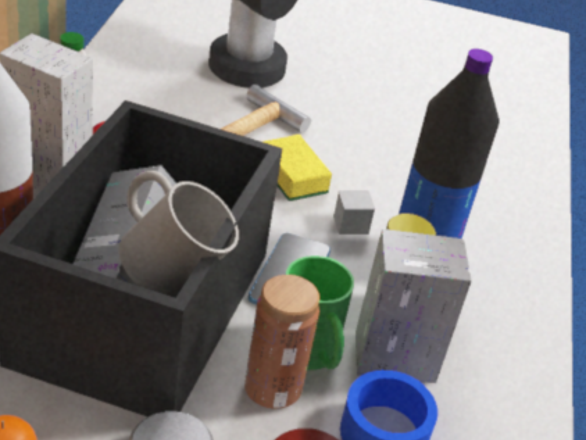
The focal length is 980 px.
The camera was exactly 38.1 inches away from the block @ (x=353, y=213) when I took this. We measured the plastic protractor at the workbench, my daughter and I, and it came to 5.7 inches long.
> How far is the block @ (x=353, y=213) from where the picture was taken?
38.1 inches.
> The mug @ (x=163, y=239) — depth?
~28.9 inches.
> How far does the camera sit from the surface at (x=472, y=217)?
~40.8 inches.
